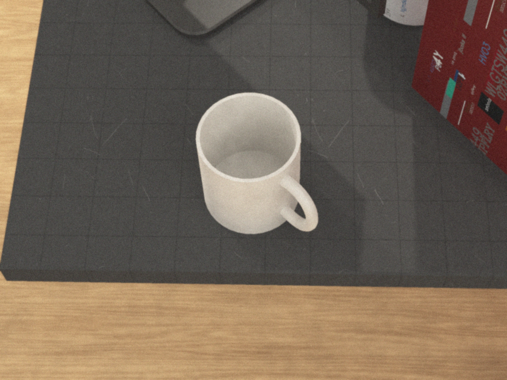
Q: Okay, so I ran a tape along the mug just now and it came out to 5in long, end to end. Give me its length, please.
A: 5in
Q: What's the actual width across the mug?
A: About 3.4in
